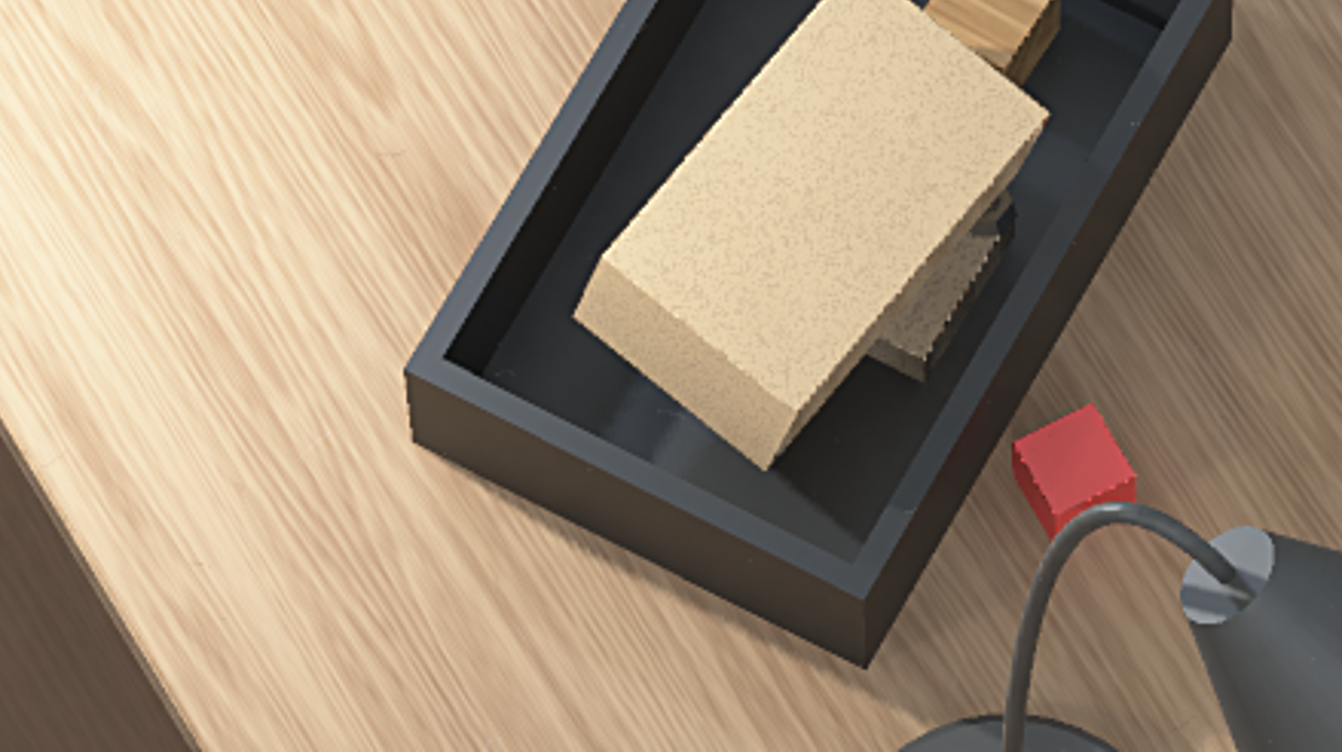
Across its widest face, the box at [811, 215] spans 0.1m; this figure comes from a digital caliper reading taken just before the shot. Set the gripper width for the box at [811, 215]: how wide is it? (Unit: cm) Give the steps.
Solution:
Real size = 10.0 cm (given)
Answer: 10.0 cm
